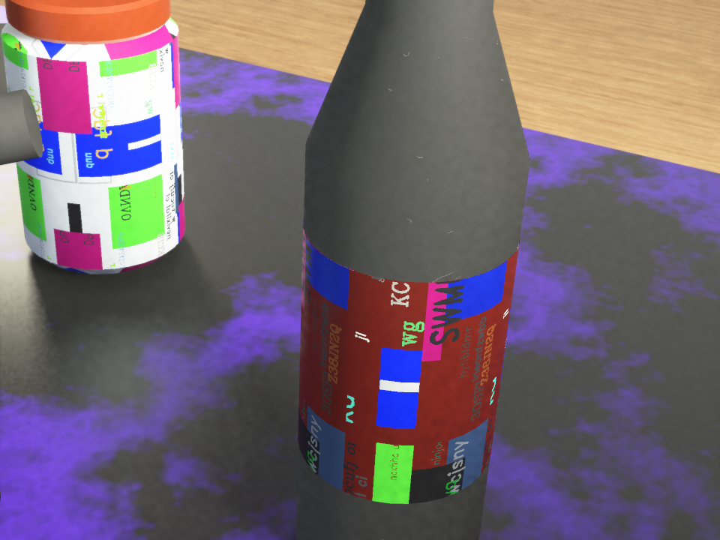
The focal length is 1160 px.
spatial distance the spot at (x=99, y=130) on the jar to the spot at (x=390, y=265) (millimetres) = 215
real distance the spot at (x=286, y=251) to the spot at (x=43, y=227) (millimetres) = 109
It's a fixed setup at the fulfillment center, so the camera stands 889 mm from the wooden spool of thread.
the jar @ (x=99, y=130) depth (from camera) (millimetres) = 468
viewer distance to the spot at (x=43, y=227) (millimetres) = 497
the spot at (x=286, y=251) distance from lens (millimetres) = 534
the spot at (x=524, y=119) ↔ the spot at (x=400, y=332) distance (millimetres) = 2772
